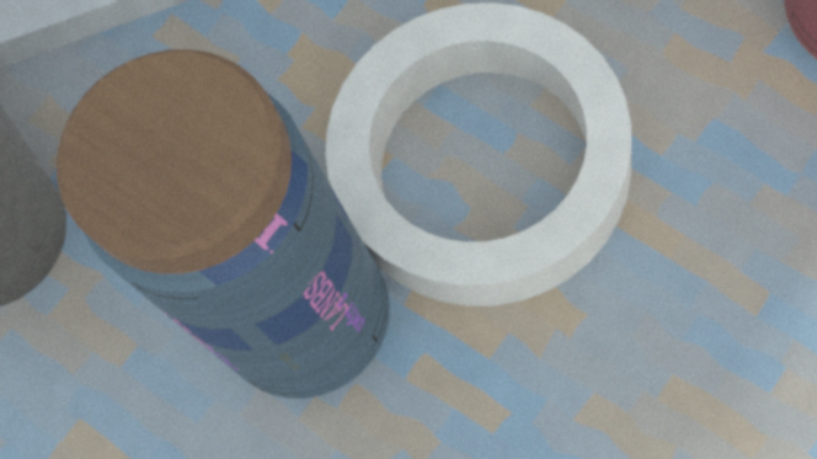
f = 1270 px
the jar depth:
0.302 m
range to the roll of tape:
0.458 m
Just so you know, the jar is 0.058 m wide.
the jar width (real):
0.058 m
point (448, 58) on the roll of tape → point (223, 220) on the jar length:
0.175 m
